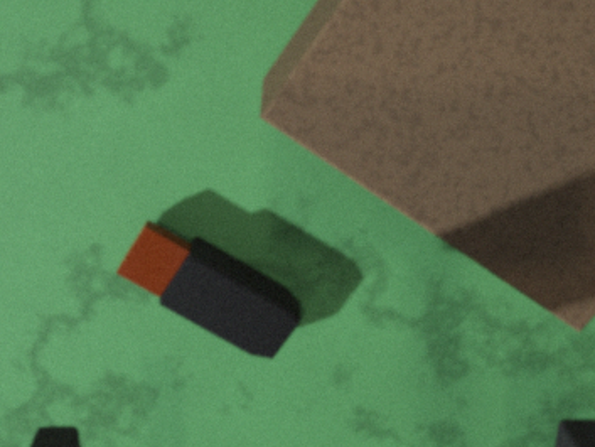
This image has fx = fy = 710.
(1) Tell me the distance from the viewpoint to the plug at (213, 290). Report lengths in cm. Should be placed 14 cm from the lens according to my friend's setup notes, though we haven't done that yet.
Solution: 18.5
